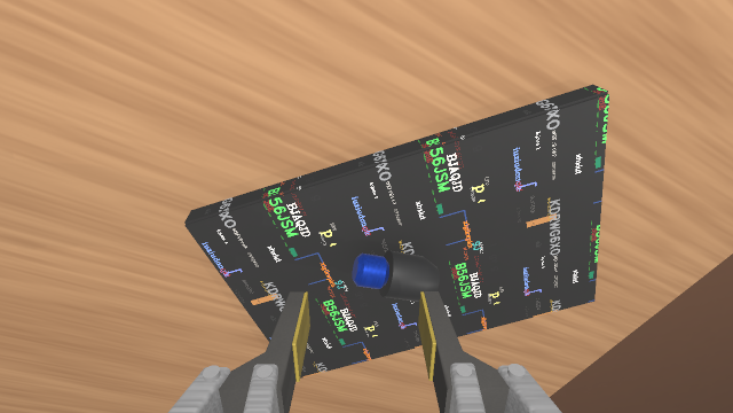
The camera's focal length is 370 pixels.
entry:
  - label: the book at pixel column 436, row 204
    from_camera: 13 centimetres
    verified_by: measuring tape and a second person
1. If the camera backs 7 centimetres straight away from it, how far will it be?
20 centimetres
